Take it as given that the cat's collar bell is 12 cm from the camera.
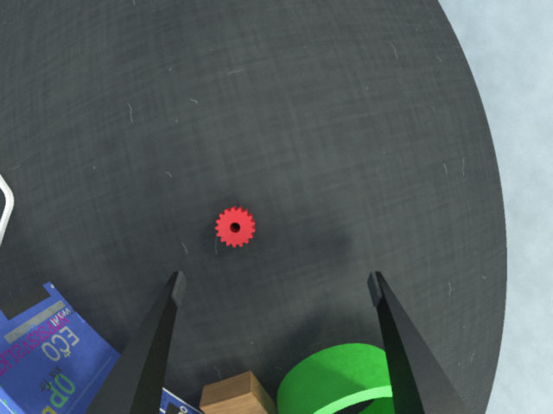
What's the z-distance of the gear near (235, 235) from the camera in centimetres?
about 13.3 cm
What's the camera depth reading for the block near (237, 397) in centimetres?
about 13.1 cm
